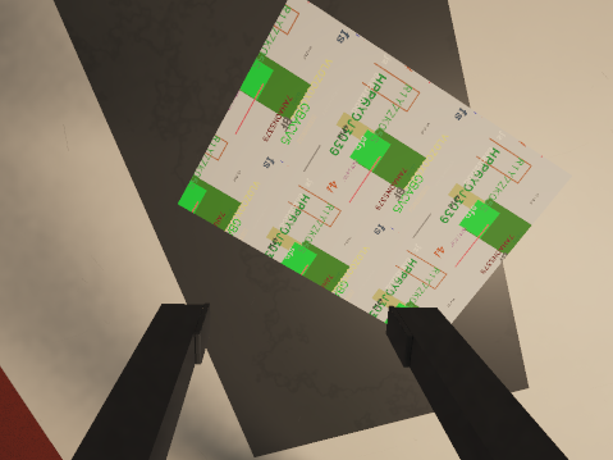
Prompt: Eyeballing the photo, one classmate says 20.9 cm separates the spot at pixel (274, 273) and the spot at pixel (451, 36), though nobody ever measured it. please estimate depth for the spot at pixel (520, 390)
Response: 46.1 cm

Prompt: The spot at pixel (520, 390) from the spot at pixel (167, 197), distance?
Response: 41.8 cm

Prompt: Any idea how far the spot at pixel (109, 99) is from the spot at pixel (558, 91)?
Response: 39.3 cm

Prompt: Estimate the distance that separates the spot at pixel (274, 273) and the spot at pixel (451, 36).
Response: 26.1 cm

